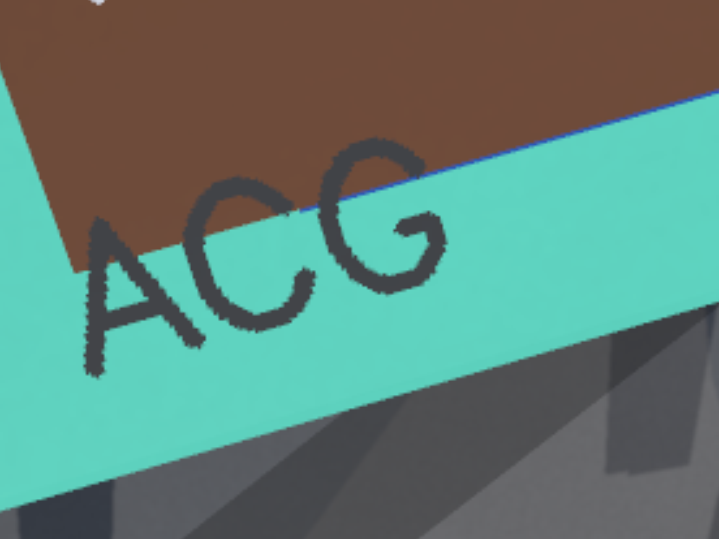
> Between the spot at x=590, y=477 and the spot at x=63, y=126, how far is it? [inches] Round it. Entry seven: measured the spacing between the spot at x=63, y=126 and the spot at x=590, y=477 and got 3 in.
3 in.
